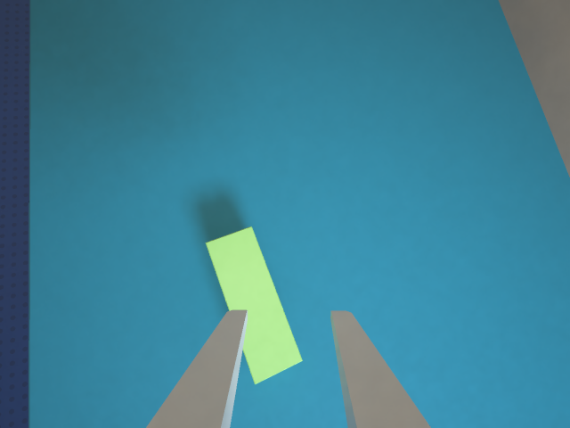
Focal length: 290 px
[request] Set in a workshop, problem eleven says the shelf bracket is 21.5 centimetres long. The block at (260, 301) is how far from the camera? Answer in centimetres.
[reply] about 19.8 centimetres
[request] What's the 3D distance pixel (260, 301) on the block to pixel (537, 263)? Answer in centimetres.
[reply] about 29.1 centimetres
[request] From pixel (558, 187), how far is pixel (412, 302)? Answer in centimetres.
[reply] about 22.8 centimetres
